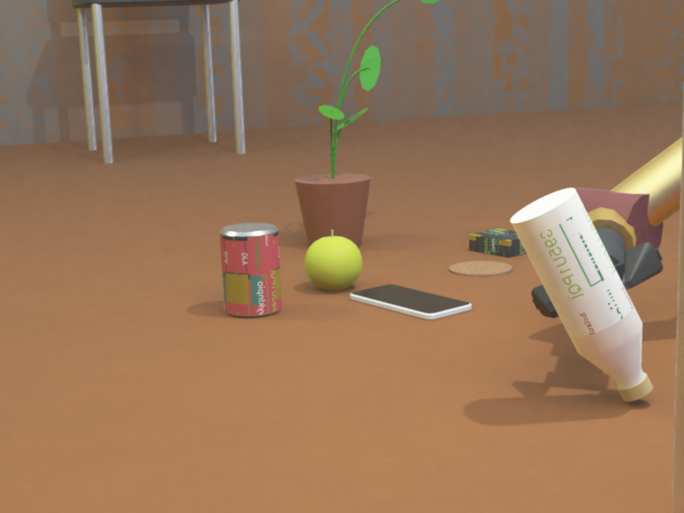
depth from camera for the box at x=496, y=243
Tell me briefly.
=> The box at x=496, y=243 is at a depth of 67.5 inches.
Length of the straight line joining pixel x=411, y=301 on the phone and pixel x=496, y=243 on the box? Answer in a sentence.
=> Measured in 3D, the distance from pixel x=411, y=301 on the phone to pixel x=496, y=243 on the box is 13.3 inches.
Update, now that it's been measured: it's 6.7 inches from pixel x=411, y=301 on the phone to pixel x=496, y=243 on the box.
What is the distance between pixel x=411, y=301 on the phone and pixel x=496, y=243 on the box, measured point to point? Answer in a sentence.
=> A string stretched from pixel x=411, y=301 on the phone to pixel x=496, y=243 on the box would measure 6.7 inches.
